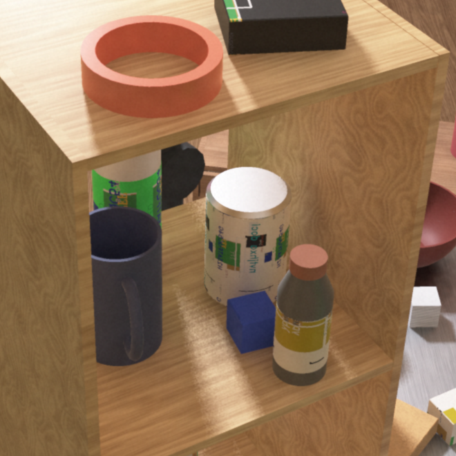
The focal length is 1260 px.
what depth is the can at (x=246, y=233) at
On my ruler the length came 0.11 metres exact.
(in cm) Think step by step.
True span ≈ 11.0 cm (from the question)
Opposite edges: (245, 294), (249, 167)
Apparent span = √((249 − 245)² + (294 − 167)²) = 127 px
Distance from the camera = focal length × true span ÷ apparent span = 1260 × 11.0 ÷ 127 = 109.1 cm
